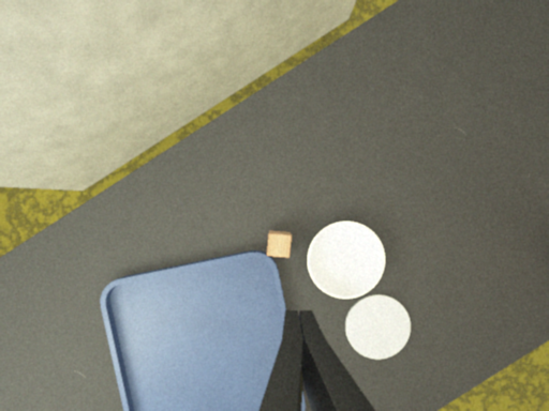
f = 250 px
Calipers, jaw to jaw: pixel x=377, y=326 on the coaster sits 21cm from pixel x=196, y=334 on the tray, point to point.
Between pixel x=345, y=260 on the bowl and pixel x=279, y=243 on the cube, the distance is 8.3cm.
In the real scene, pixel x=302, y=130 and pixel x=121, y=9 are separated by 32.5cm, point to point.
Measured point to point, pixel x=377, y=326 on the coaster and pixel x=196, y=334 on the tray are 21cm apart.
